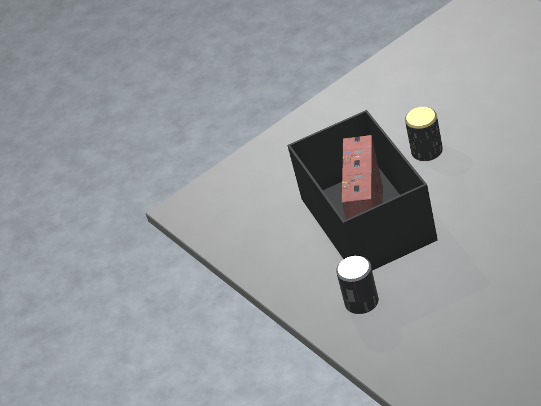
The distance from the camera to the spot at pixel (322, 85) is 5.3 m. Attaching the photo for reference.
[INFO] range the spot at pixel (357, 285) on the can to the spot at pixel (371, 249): 0.14 m
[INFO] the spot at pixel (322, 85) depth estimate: 5.3 m
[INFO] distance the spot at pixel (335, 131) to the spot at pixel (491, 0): 0.73 m
